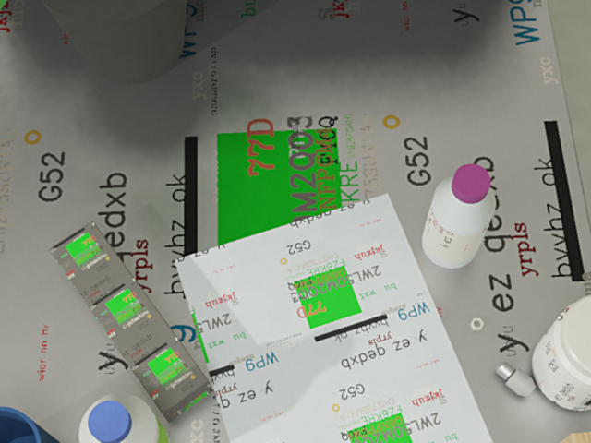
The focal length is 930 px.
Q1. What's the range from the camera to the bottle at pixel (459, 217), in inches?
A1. 29.9

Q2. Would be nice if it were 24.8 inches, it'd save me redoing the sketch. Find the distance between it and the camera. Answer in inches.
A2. 29.9

